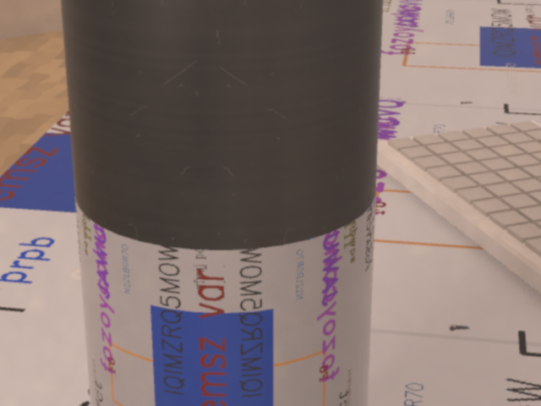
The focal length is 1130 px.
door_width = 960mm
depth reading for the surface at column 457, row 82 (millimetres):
948
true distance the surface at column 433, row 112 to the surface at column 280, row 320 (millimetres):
593
